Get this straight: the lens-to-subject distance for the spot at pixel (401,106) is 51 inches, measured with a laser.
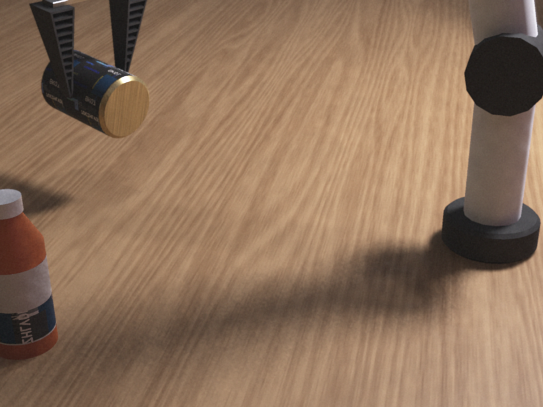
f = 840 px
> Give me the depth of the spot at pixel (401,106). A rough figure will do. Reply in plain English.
The depth is 51 inches.
